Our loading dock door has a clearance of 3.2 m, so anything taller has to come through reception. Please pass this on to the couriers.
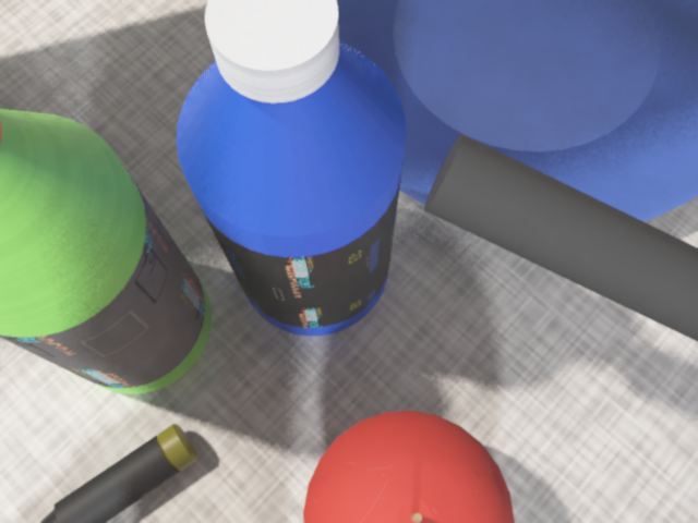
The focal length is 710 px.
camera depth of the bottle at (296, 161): 0.182 m.
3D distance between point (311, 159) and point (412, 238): 0.146 m.
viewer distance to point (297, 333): 0.307 m.
